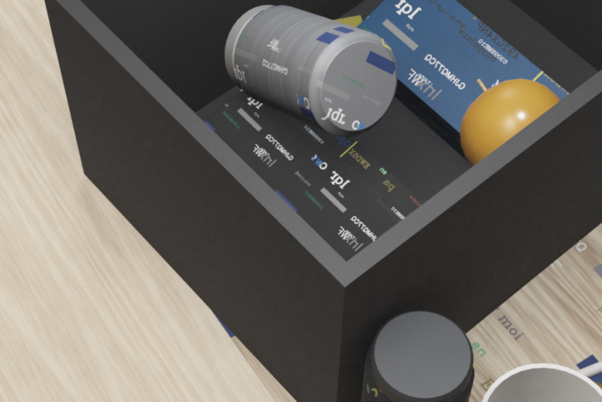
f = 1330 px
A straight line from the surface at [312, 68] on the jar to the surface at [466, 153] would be 0.142 metres long.
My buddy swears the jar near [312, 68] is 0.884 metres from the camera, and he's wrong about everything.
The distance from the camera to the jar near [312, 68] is 0.861 metres.
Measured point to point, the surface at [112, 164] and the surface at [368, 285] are 0.281 metres apart.
